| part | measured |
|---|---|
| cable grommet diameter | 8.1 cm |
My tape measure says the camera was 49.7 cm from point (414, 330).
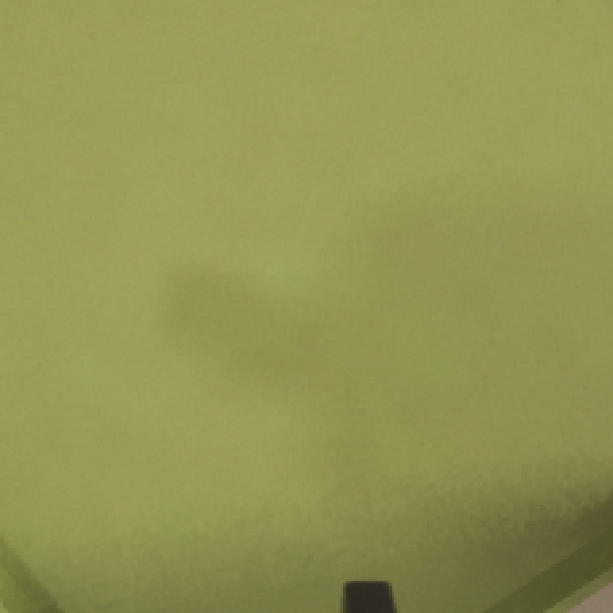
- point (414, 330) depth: 49.7 cm
